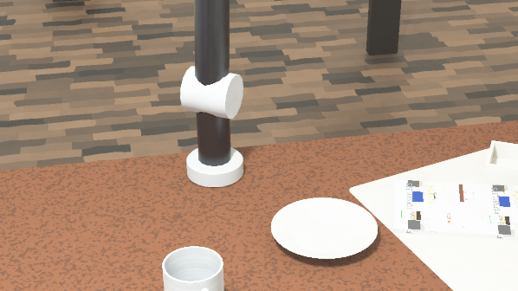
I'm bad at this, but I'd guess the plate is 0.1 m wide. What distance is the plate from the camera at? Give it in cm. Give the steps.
Physical span ~ 17.9 cm
Opposite edges: (271, 228), (377, 228)
Span in the image = 377 - 271 = 106 px
Focal length ~ 1040 px
Depth = focal length * physical span / span in the image = 1040 * 17.9 / 106 = 175.6 cm
